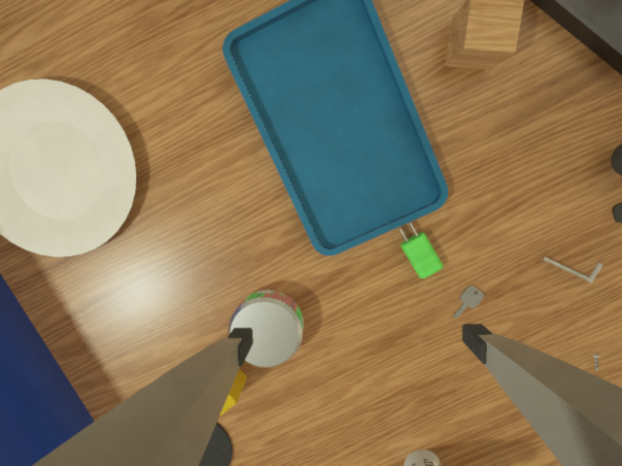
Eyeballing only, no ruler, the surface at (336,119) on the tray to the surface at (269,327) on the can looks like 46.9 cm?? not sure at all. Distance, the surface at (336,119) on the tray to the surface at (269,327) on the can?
Around 24.3 cm
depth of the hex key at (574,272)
Around 38.5 cm
